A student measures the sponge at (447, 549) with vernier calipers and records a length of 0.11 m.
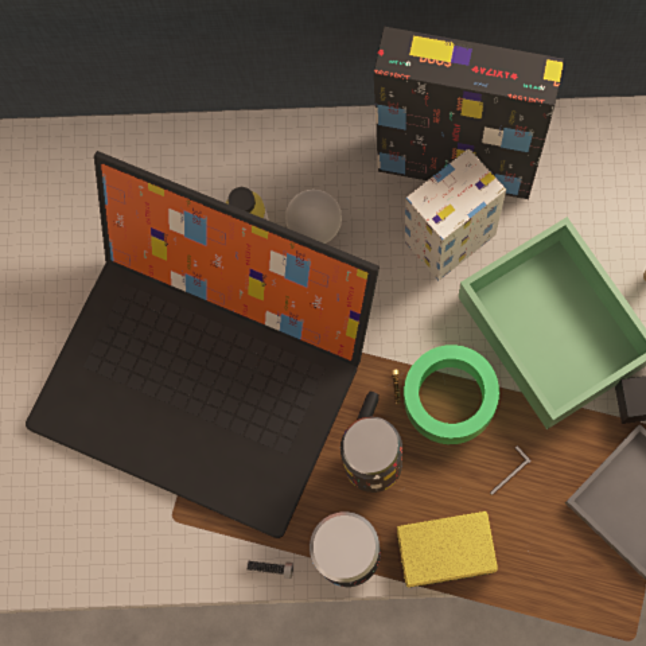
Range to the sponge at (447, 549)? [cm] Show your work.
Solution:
Real span = 11.0 cm (as stated)
Endpoints: (402, 557), (492, 541)
Span in the image = √((492 - 402)² + (557 - 541)²) = 91 px
Focal length ≈ 1300 px
Distance from the camera = focal length × real span / span in the image = 1300 × 11.0 / 91 = 157.1 cm
